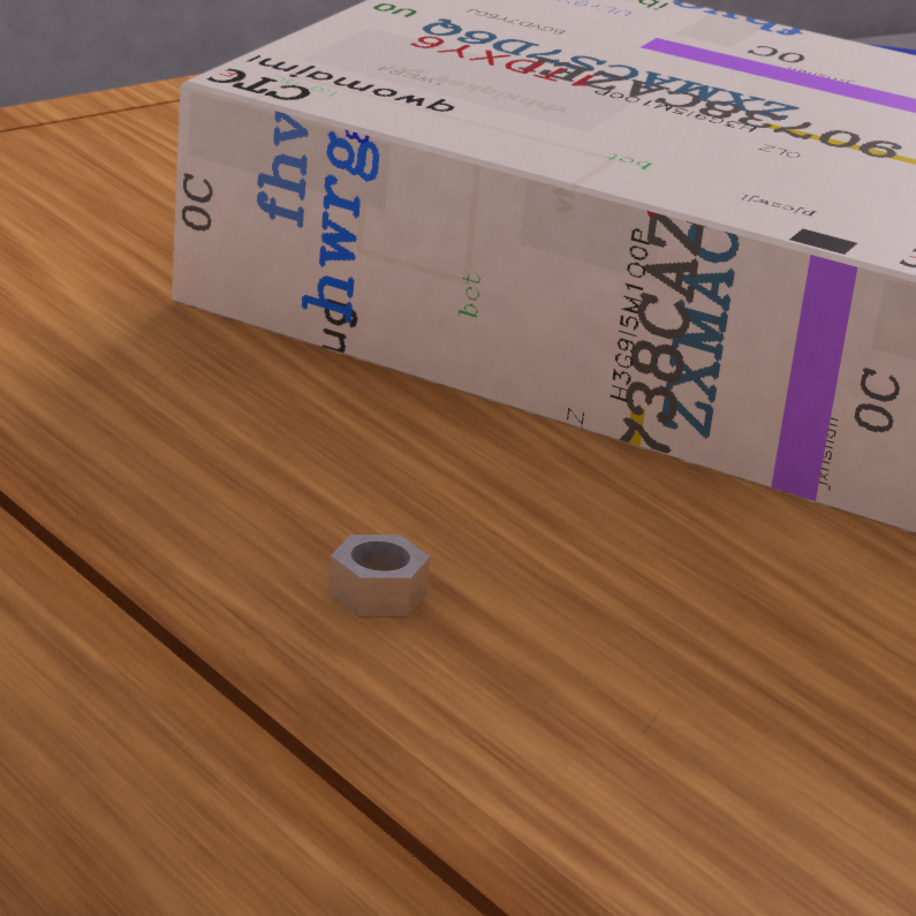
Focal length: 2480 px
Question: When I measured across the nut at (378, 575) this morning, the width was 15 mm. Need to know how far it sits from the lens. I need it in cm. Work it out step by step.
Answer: Physical size ≈ 1.5 cm (given)
Opposite edges: (330, 576), (428, 576)
Apparent size = 428 - 330 = 98 px
Depth = focal length * physical size / apparent size = 2480 * 1.5 / 98 = 38.0 cm
